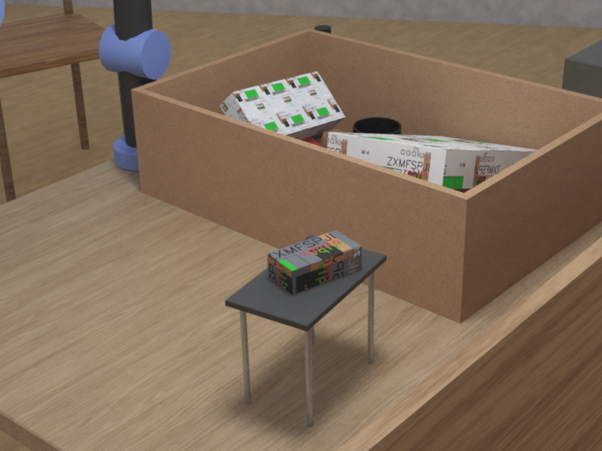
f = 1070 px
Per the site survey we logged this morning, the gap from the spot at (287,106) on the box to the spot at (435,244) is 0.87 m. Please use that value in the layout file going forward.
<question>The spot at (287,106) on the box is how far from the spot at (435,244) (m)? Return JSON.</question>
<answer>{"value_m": 0.87}</answer>
